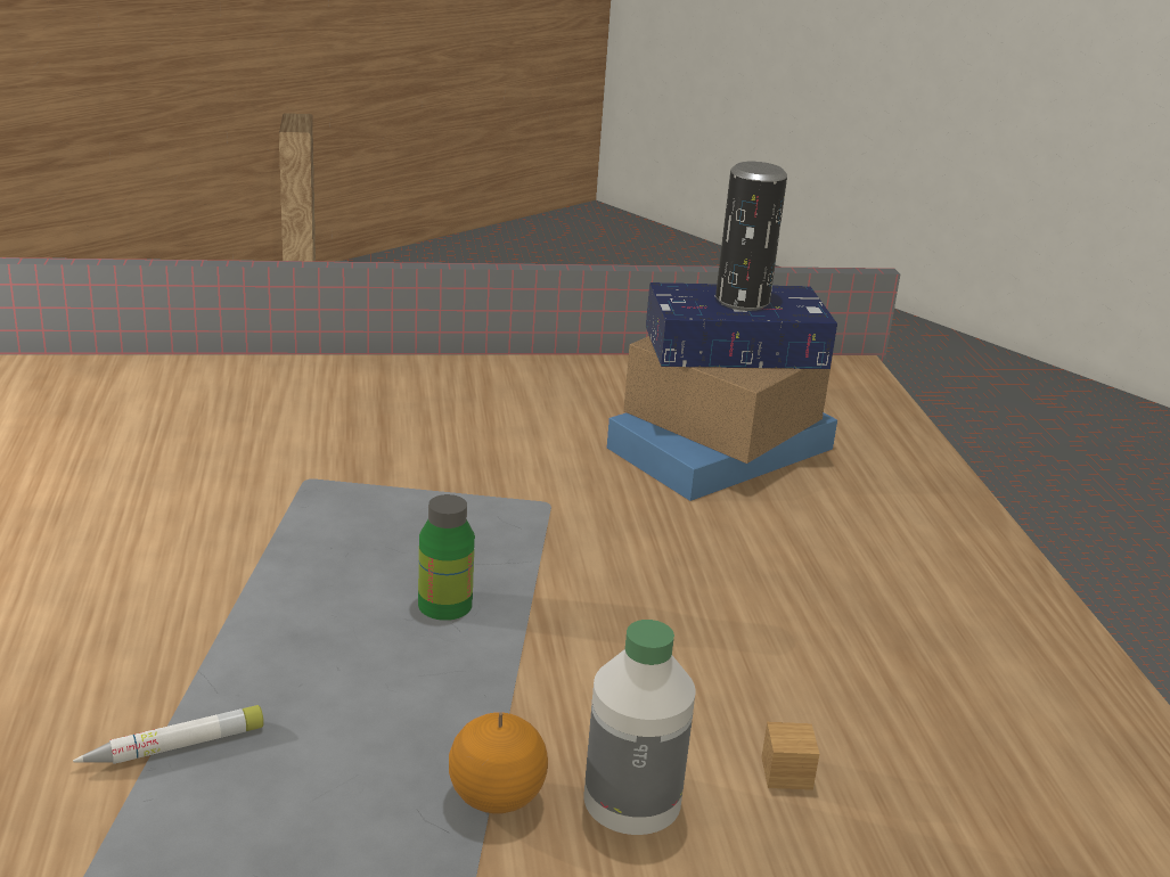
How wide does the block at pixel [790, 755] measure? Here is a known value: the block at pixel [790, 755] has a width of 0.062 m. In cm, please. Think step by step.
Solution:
Actual span = 6.2 cm (given)
Answer: 6.2 cm
